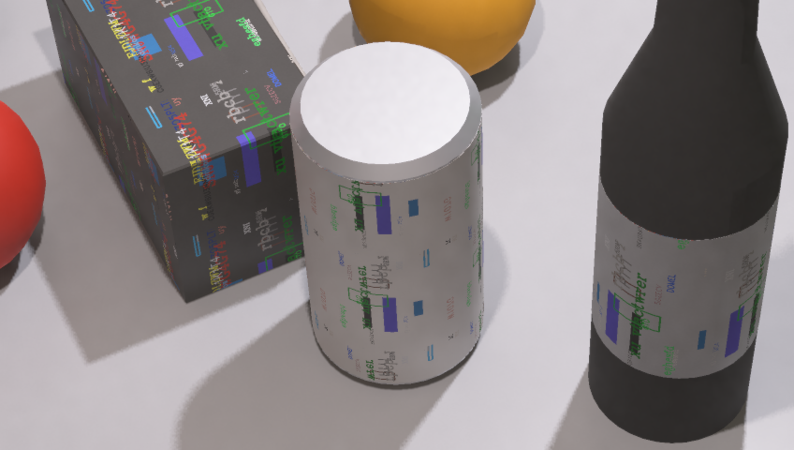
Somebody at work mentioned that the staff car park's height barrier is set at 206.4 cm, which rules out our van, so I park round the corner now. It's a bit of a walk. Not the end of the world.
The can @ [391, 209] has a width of 6.4 cm.
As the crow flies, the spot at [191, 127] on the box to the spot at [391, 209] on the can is 10.5 cm.
